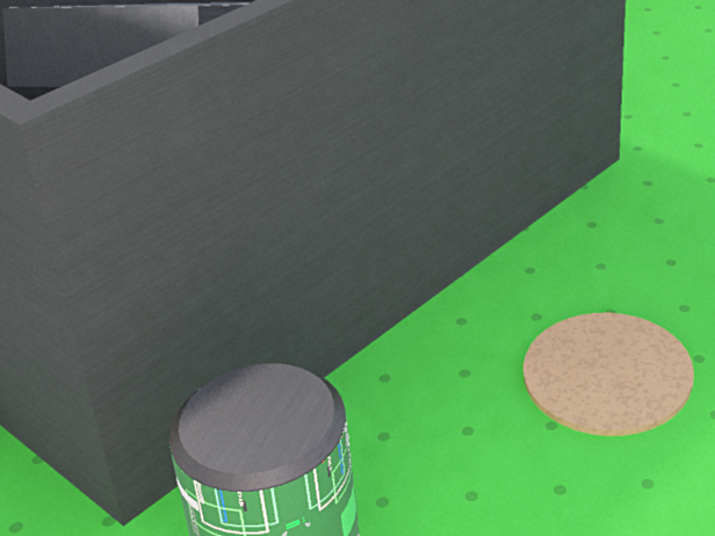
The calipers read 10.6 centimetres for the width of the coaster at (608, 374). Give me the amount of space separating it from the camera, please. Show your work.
Actual span ~ 10.6 cm (your figure)
Edges: (524, 374), (693, 374)
Apparent span = 693 - 524 = 169 px
Focal length ~ 1240 px
Depth = focal length * actual span / apparent span = 1240 * 10.6 / 169 = 77.8 cm
